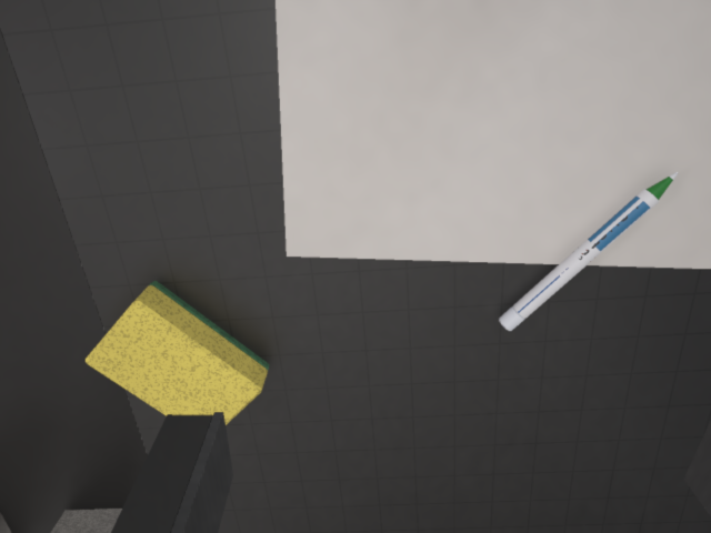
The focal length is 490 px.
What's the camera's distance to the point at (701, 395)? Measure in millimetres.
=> 370 mm
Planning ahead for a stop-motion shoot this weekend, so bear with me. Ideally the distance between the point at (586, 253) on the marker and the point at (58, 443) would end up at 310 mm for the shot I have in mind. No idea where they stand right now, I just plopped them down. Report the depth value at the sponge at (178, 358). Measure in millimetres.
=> 332 mm
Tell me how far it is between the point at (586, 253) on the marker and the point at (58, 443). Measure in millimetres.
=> 1582 mm
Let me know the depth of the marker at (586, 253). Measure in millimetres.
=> 313 mm
